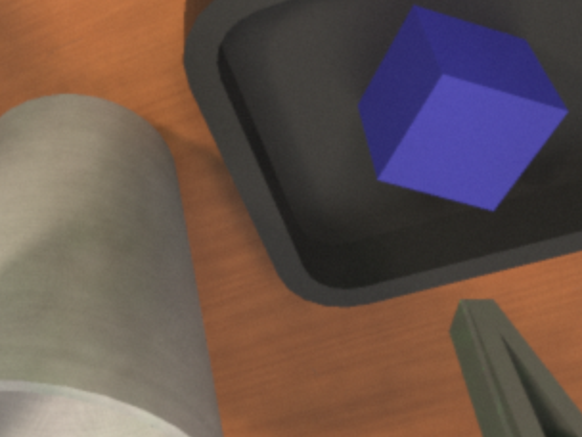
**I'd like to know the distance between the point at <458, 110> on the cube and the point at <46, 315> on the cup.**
10.6 cm

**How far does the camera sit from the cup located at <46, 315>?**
15.9 cm

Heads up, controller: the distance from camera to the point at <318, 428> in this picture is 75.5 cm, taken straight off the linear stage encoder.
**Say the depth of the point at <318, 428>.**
75.5 cm

